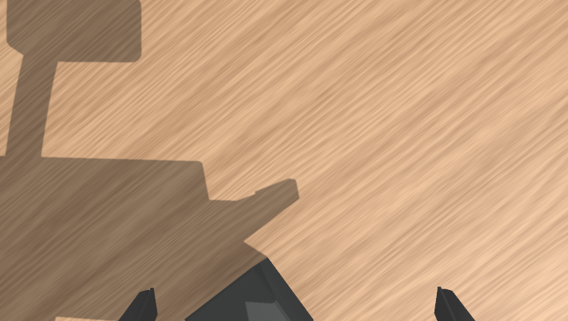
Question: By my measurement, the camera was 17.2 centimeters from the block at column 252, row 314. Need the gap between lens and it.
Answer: 17.2 centimeters

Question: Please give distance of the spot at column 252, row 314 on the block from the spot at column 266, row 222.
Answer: 4.6 centimeters

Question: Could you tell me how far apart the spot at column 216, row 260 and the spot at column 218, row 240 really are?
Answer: 0.9 centimeters

